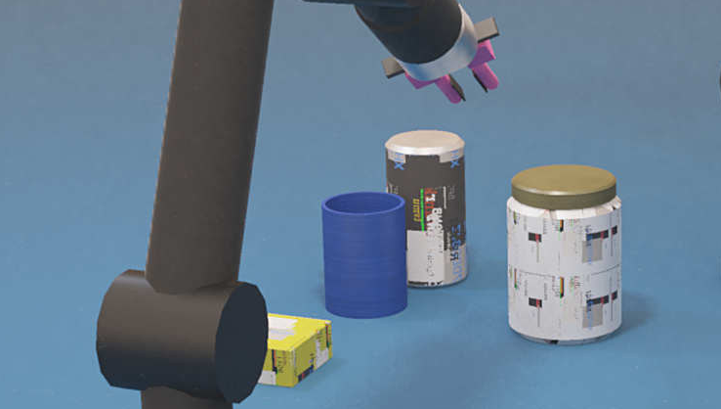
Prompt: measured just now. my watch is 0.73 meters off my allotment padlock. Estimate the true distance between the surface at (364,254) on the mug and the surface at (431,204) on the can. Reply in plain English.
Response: About 0.09 meters apart.

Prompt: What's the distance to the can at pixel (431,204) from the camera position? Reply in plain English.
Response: Its depth is about 1.88 meters.

